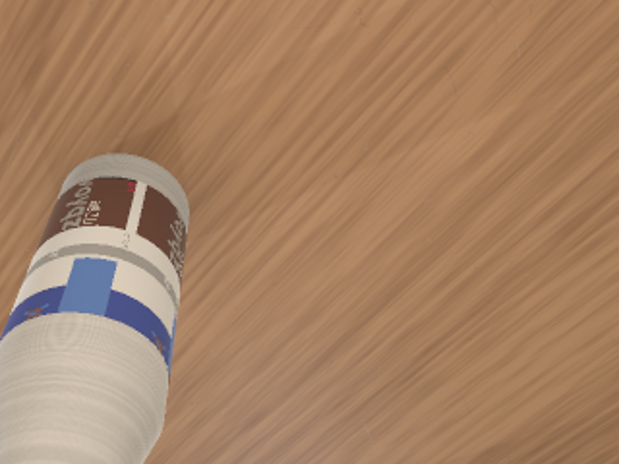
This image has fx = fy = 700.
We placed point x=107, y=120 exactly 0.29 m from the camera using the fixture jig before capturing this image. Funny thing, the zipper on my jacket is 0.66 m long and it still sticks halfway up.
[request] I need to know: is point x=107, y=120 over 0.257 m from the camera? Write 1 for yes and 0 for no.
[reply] 1
